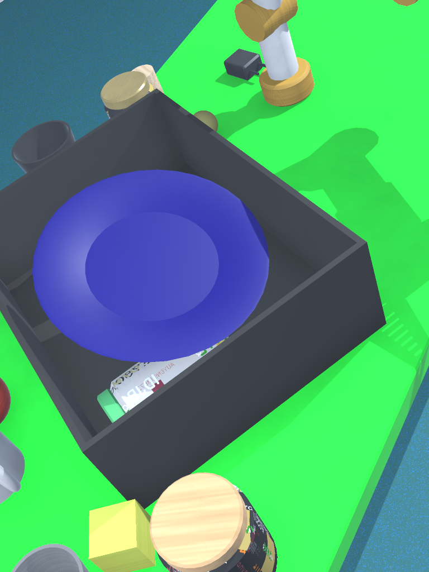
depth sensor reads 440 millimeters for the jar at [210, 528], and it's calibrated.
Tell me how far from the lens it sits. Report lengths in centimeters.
44 cm
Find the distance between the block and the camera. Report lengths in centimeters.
50.4 cm
